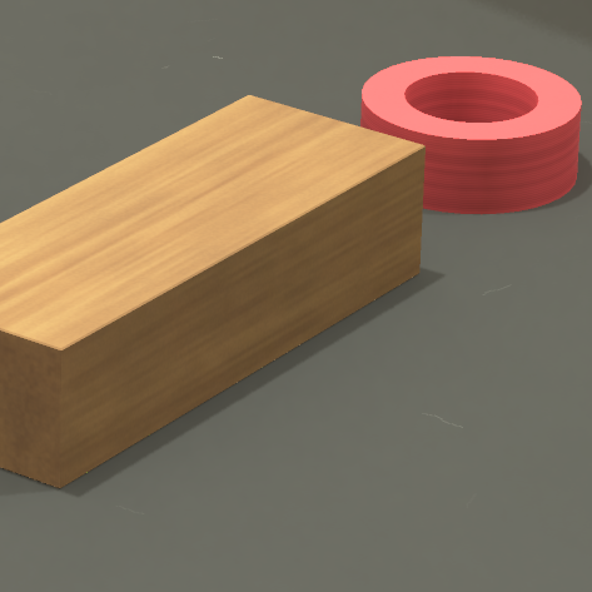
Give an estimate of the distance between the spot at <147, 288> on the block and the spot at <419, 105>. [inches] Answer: 6.5
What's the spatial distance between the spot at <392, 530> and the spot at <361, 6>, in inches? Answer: 11.6
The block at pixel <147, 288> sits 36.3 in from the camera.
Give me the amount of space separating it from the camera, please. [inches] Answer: 36.3
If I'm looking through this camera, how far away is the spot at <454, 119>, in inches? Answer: 42.4
